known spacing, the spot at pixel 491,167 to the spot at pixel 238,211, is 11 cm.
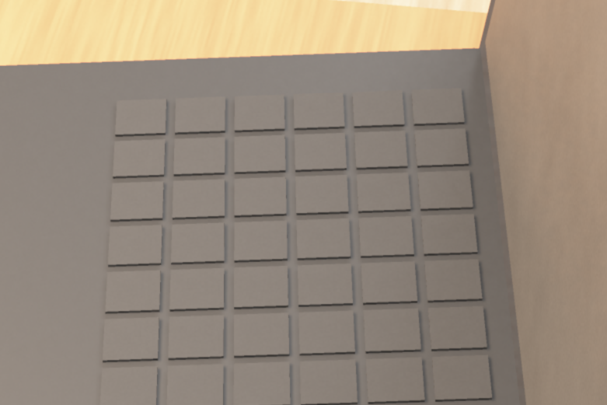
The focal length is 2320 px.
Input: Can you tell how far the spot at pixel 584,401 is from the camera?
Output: 79 cm
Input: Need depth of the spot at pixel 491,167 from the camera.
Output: 99.2 cm
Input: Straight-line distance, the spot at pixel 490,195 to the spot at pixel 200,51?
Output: 17.2 cm
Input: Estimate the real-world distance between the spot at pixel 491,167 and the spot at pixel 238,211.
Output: 11 cm
